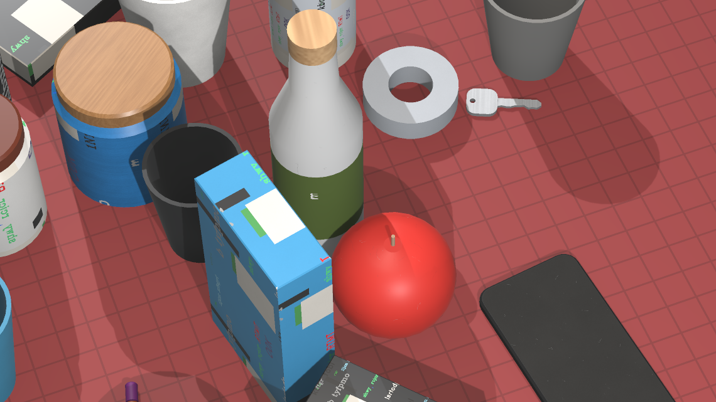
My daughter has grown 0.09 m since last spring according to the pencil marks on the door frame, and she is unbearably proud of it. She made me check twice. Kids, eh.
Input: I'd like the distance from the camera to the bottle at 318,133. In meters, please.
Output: 1.31
